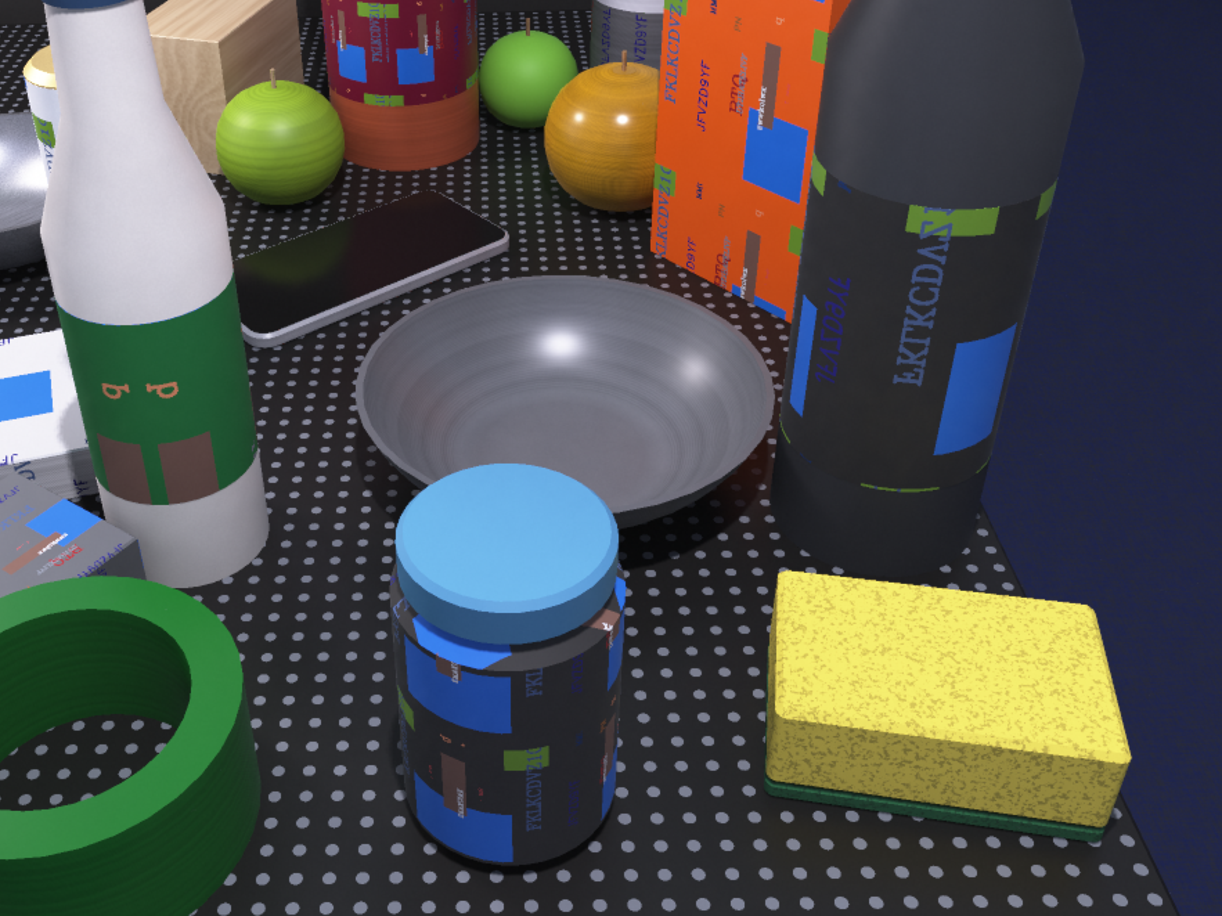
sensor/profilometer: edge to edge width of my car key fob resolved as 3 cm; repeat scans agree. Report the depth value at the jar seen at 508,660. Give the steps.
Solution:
Actual span ≈ 6.1 cm
Edges: (396, 664), (620, 664)
Span in the image = 620 - 396 = 224 px
Focal length ≈ 1360 px
Depth = focal length * actual span / span in the image = 1360 * 6.1 / 224 = 37.0 cm
